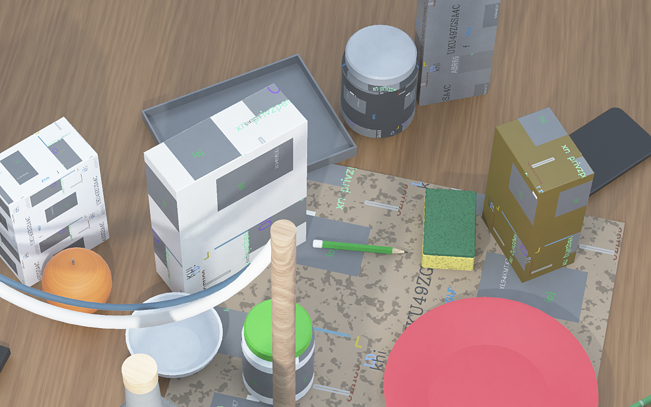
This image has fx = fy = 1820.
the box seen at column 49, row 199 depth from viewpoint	1.9 m
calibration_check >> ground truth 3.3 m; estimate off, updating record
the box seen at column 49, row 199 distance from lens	3.3 m
